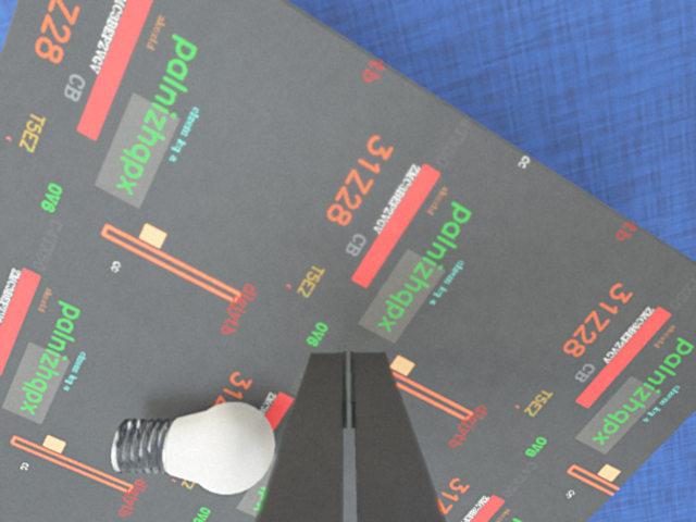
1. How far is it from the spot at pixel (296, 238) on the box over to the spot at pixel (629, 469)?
10 centimetres
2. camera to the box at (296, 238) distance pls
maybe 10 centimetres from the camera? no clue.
11 centimetres
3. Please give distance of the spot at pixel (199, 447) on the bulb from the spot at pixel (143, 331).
3 centimetres
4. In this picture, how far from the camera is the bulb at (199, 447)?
10 centimetres
